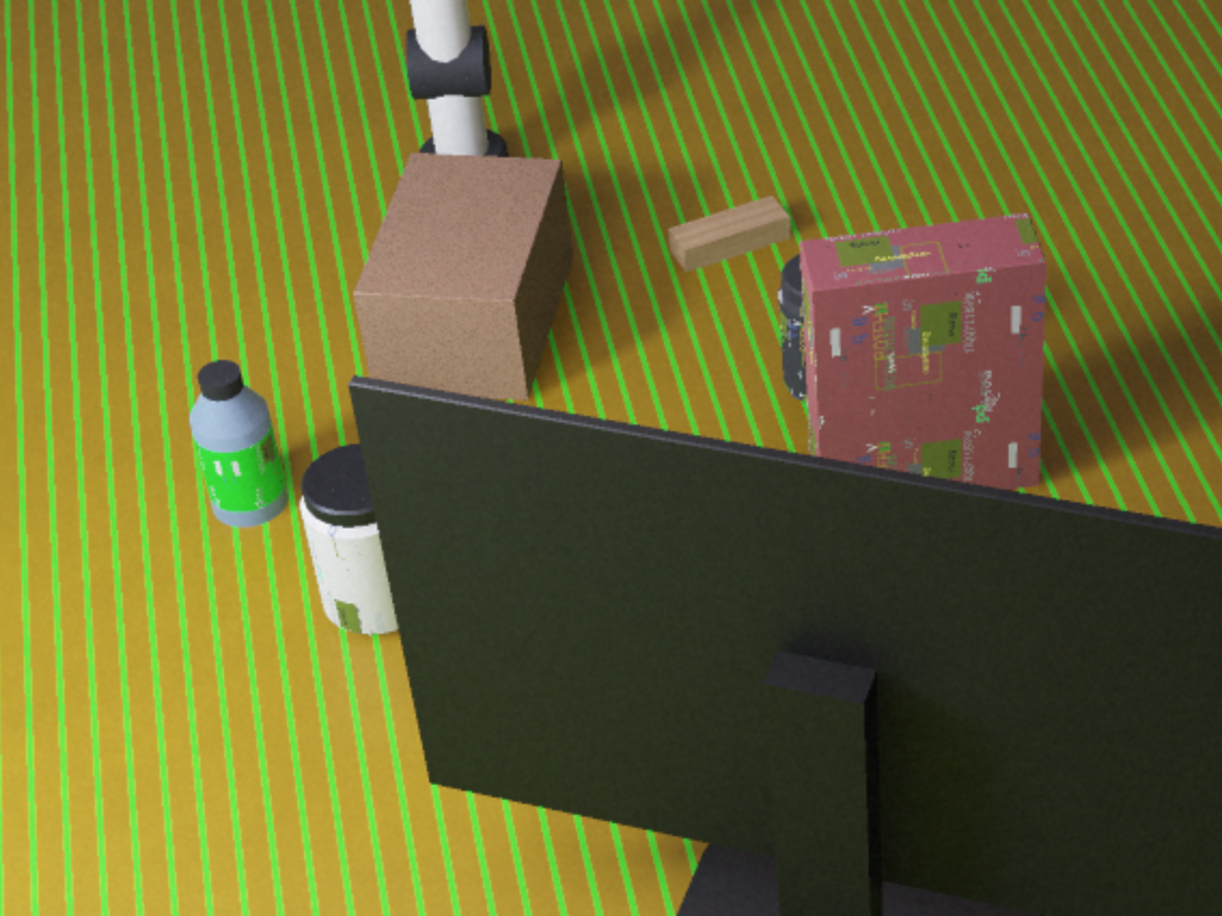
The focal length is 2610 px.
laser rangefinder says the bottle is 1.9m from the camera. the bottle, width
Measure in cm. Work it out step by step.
Depth = 190.0 cm, as given
Endpoints: (199, 452), (272, 433)
Size in the image = √((272 − 199)² + (452 − 433)²) = 75 px
Real size = depth × size in the image / focal length = 190.0 × 75 / 2610 = 5.5 cm
